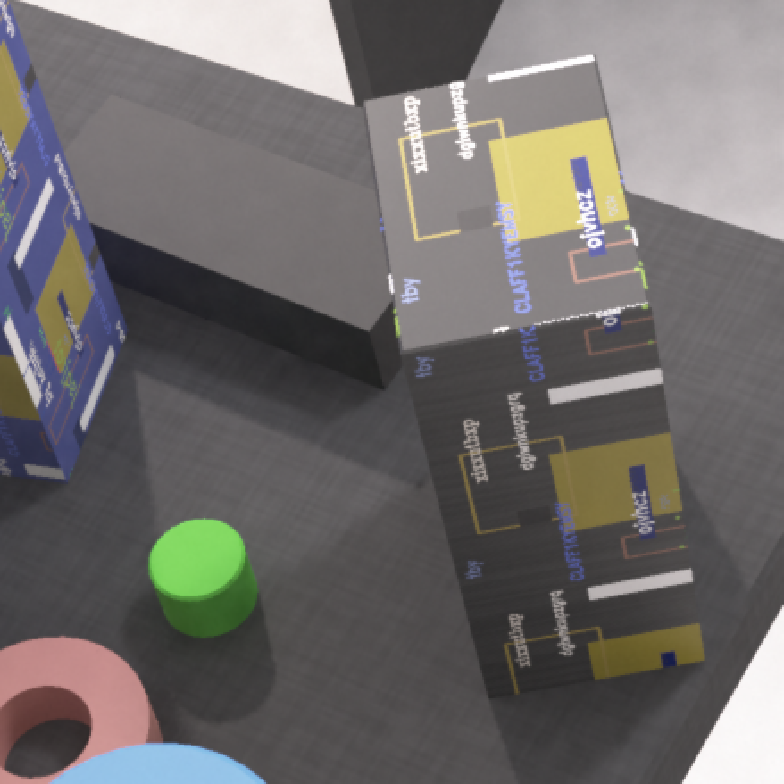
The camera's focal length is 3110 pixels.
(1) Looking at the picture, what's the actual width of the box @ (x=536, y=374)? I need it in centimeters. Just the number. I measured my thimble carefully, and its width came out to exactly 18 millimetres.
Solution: 6.4
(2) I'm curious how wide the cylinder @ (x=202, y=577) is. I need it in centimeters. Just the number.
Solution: 2.9
